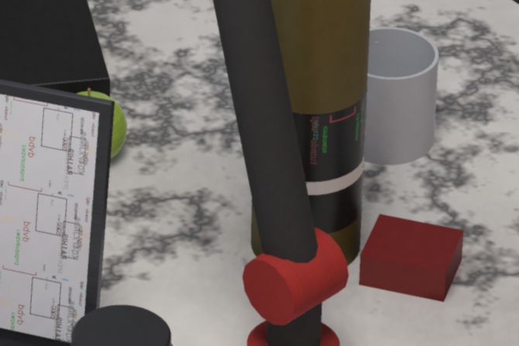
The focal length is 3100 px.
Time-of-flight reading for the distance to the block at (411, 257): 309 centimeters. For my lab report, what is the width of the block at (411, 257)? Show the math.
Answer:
Depth: about 309.0 cm (from the question)
Endpoints: (363, 247), (458, 267)
Apparent span = sqrt((458 - 363)^2 + (267 - 247)^2) = 97 px
Actual span = depth * apparent span / focal length = 309.0 * 97 / 3100 = 9.7 cm
